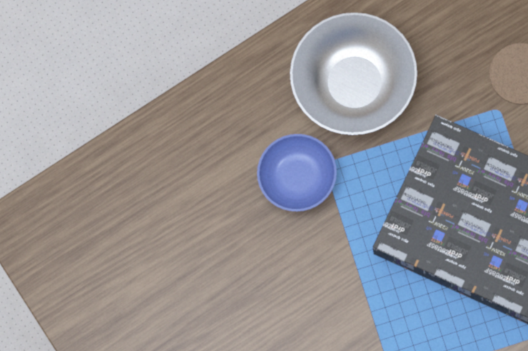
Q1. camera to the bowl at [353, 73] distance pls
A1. 3.01 m

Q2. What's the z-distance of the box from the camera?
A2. 2.9 m

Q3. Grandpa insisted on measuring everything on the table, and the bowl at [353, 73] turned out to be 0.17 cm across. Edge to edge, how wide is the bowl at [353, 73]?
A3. 0.17 cm can't be right. It looks like about 0.17 m.

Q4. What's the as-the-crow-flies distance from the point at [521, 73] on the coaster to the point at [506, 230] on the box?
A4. 0.24 m

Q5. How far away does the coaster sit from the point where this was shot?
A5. 3.01 m

